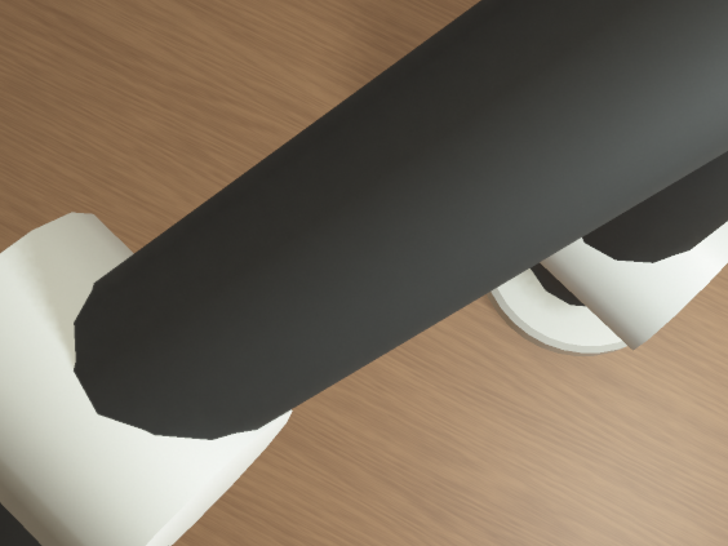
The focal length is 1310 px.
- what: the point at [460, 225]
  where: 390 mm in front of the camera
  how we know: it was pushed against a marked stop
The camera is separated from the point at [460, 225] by 390 mm.
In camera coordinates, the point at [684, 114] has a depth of 358 mm.
